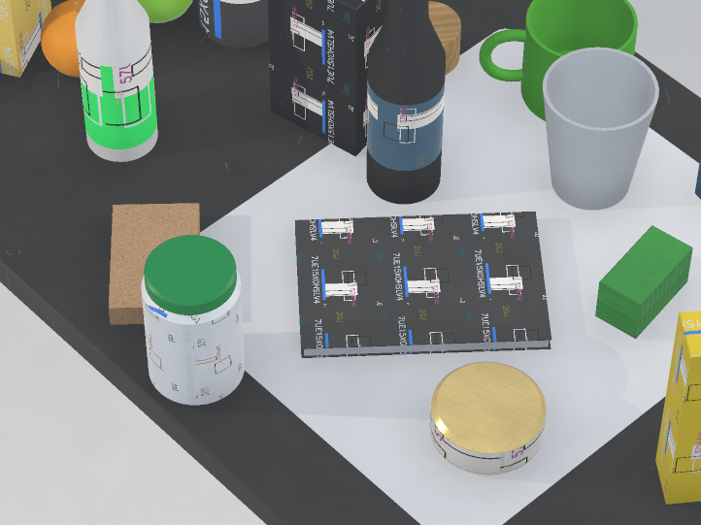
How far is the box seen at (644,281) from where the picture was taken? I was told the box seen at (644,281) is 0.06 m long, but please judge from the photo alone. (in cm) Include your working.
Actual size ≈ 8.4 cm
Endpoints: (607, 322), (680, 240)
Size in the image = sqrt((680 - 607)^2 + (322 - 240)^2) = 110 px
Focal length ≈ 2650 px
Distance from the camera = focal length * actual size / size in the image = 2650 * 8.4 / 110 = 202.4 cm
